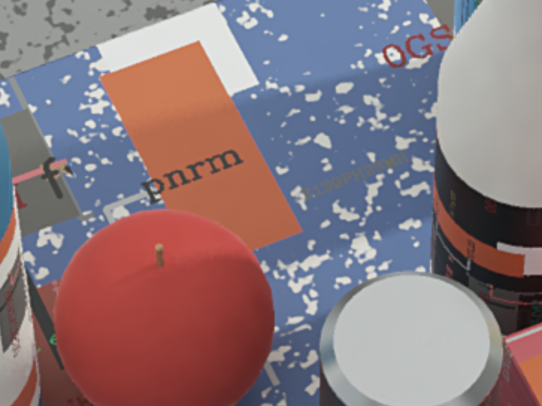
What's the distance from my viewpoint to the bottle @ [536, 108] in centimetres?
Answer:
The camera is 101.7cm from the bottle @ [536, 108].
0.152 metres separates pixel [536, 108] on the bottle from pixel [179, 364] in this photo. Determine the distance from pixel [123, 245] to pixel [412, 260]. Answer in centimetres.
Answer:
It comes to 11.9cm.
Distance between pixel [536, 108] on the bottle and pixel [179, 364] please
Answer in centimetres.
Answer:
I get 15.2cm.
